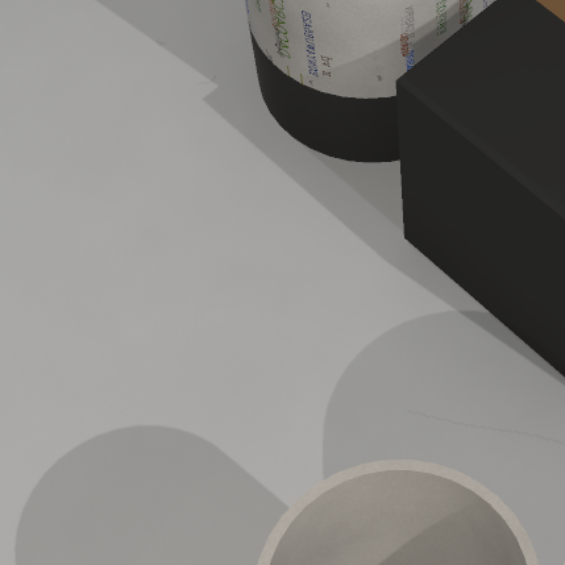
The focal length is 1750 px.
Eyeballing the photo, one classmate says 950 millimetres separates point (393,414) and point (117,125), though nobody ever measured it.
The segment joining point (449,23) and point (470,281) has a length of 87 millimetres.
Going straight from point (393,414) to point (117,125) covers 155 millimetres.
